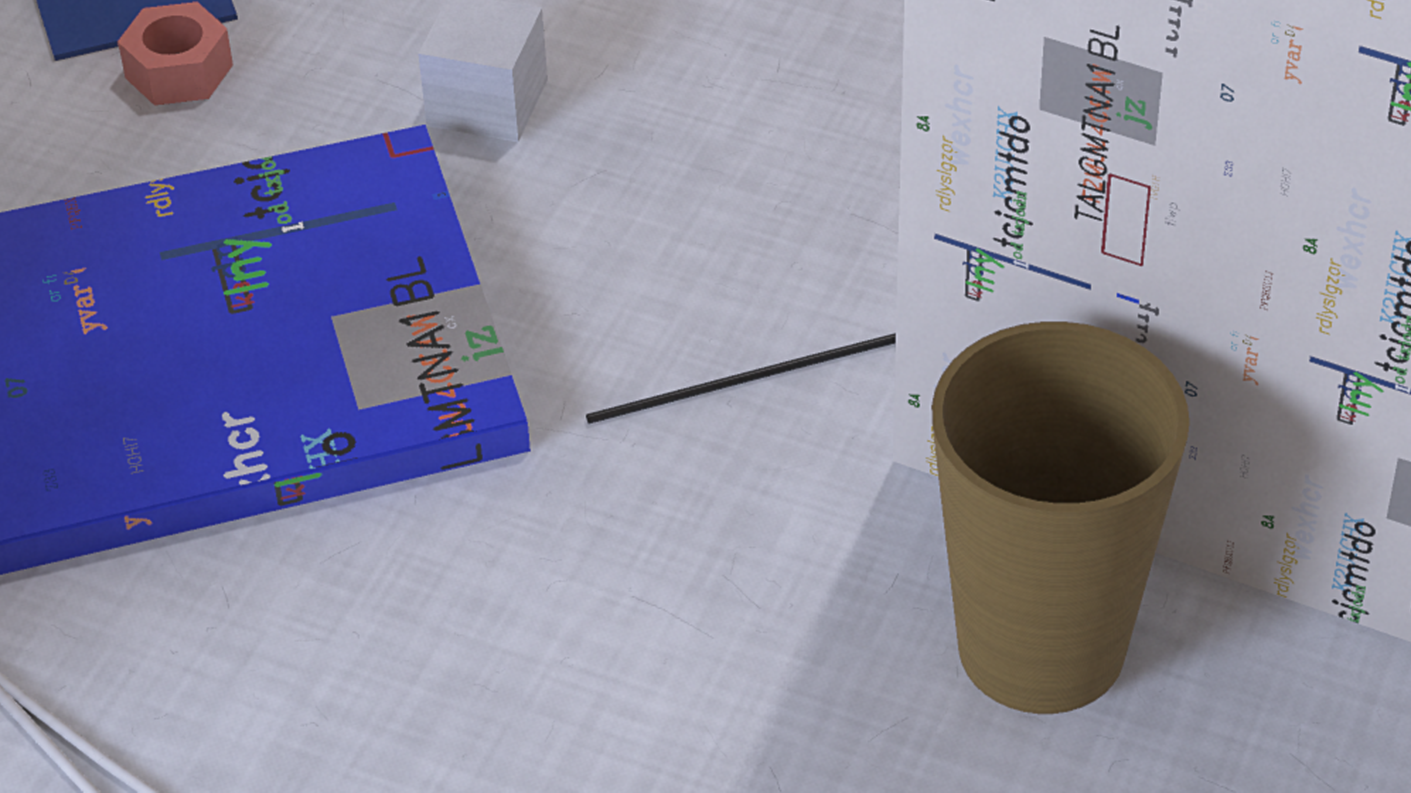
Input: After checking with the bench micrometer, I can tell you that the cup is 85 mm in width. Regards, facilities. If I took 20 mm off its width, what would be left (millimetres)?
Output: 65 mm
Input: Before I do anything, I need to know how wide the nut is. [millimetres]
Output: 50 mm
